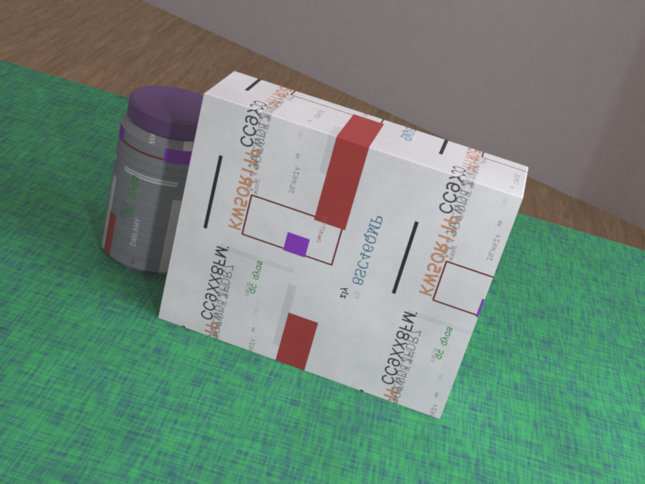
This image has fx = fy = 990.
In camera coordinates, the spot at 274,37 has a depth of 165.8 inches.
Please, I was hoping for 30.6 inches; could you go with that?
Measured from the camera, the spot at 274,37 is 165.8 inches away.
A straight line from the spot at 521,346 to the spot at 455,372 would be 5.8 inches long.
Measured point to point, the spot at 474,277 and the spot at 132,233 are 9.8 inches apart.
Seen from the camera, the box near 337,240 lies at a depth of 24.4 inches.
